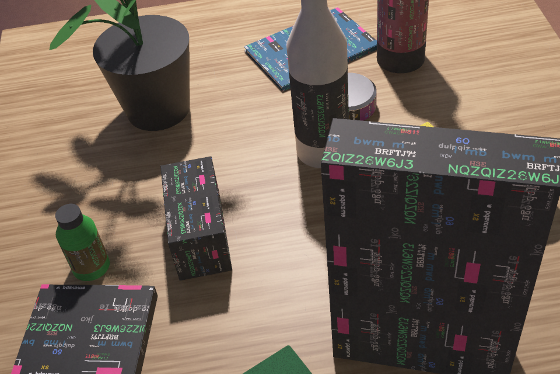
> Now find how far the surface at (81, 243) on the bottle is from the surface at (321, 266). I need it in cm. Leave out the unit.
29.4
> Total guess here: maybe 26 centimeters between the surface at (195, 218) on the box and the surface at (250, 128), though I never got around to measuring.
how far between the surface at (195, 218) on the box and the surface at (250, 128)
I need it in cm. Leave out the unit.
25.4
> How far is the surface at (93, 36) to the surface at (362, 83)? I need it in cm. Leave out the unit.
50.1
